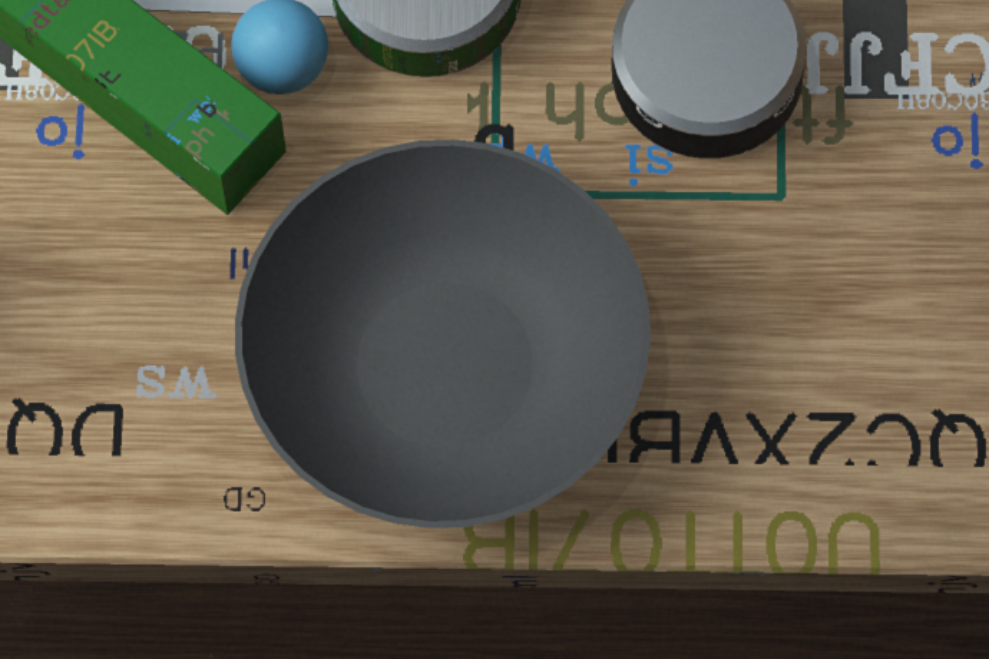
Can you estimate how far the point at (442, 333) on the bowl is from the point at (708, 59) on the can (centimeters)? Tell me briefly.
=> That's roughly 17 centimeters.
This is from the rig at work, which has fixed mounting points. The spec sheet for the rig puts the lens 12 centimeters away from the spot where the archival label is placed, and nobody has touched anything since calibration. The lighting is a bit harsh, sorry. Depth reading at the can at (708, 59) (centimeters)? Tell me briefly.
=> It's 193 centimeters away.
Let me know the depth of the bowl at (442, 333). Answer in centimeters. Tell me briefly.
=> The depth is 191 centimeters.
